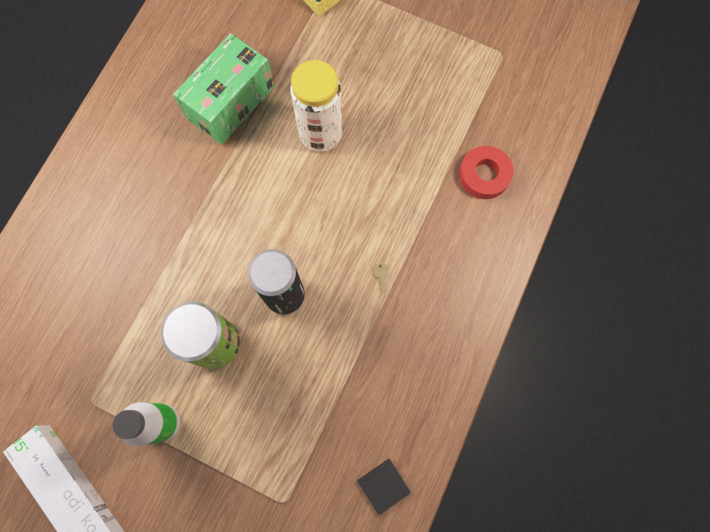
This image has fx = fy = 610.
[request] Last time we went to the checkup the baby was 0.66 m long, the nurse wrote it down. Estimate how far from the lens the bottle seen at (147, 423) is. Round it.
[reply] 0.66 m
